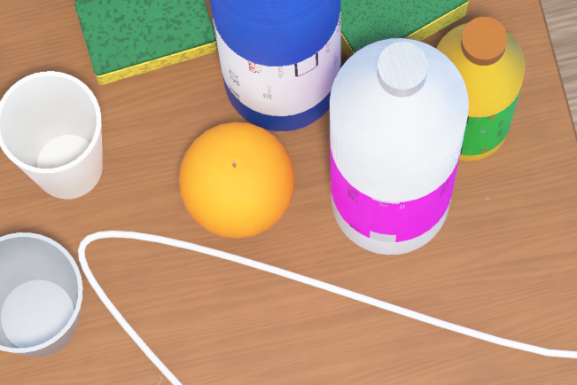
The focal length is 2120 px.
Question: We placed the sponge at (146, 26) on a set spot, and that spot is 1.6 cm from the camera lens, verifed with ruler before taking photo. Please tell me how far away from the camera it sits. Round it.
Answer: That 1.6 cm doesn't fit this picture. I'd estimate 1.6 m.

